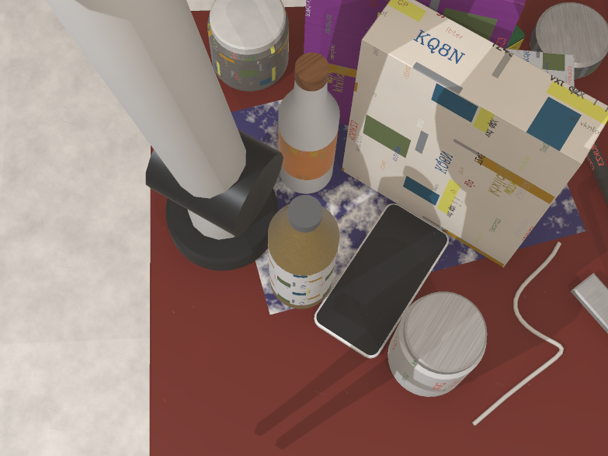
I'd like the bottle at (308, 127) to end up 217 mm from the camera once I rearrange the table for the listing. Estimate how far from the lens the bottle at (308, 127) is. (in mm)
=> 895 mm
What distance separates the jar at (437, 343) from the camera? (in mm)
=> 863 mm
